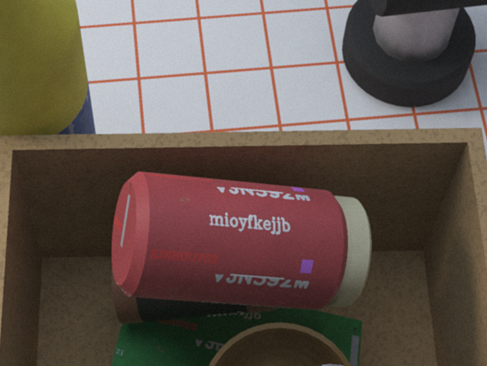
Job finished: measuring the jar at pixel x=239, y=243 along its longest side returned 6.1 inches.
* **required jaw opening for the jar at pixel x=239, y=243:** 2.8 inches
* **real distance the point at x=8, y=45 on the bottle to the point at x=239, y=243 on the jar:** 6.8 inches
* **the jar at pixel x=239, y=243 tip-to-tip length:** 6.1 inches
